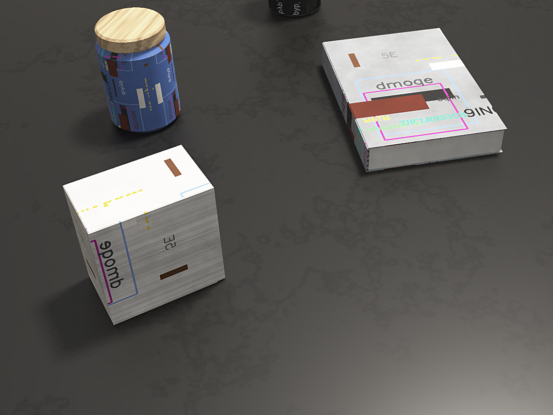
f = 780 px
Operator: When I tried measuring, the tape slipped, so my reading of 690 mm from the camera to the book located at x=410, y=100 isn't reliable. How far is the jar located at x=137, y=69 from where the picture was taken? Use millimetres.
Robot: 733 mm
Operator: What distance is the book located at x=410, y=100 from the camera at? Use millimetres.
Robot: 762 mm
